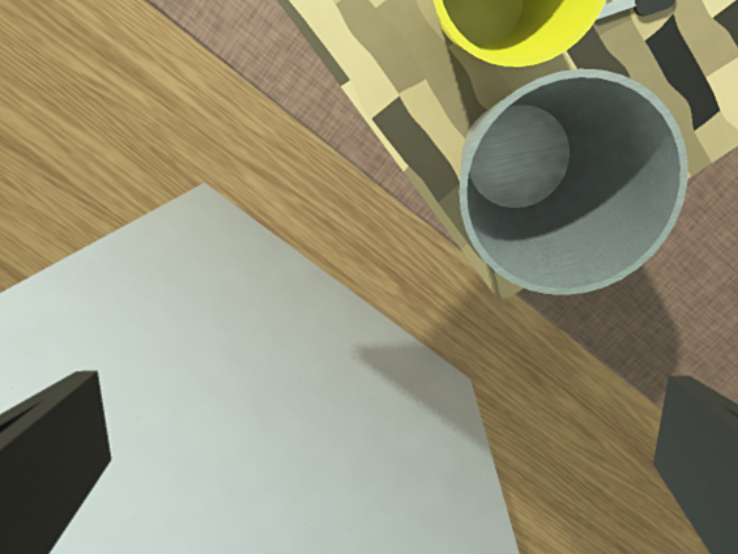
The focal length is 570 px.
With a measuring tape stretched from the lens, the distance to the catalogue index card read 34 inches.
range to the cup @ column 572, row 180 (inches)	12.3
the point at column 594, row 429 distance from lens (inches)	53.9
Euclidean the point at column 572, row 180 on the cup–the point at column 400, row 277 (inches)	37.3
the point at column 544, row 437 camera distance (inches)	54.3
